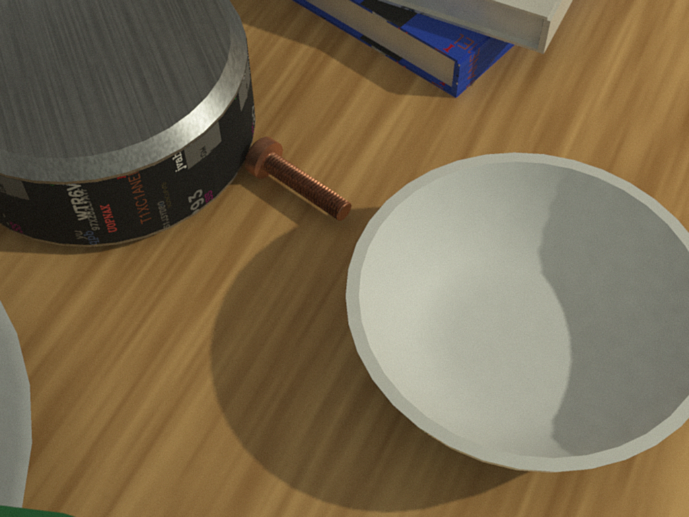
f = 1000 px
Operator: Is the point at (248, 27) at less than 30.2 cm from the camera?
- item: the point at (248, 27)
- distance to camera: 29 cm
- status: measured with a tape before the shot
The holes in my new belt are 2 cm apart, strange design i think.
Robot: Yes.
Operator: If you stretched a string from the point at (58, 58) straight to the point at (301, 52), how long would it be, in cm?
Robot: Straight line: 7.3 cm.
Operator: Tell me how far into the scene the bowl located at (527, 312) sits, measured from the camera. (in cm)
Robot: 23 cm from the camera.
